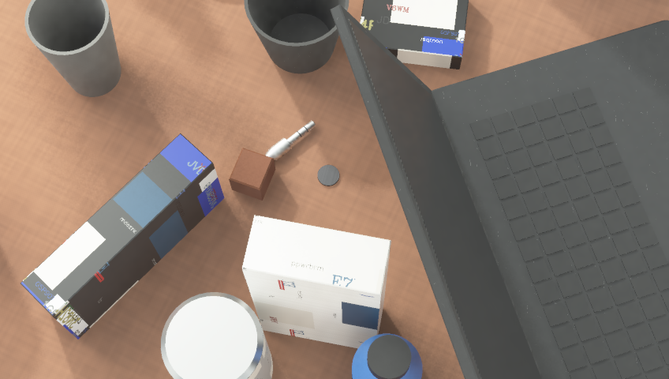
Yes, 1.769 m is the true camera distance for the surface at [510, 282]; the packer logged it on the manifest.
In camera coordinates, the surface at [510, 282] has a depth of 1.769 m.
